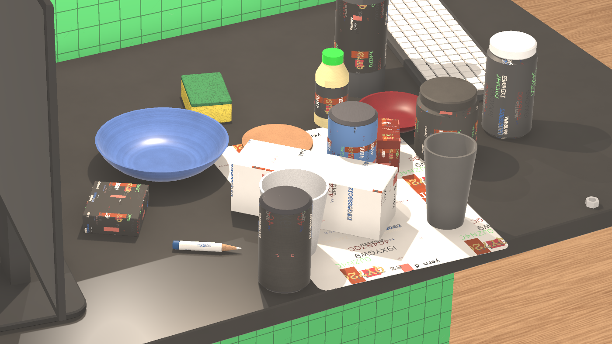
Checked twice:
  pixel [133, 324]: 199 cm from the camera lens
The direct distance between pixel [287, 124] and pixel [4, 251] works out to 43 cm.
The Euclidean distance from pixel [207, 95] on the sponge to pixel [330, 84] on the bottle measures 14 cm.
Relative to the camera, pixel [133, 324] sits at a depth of 199 cm.
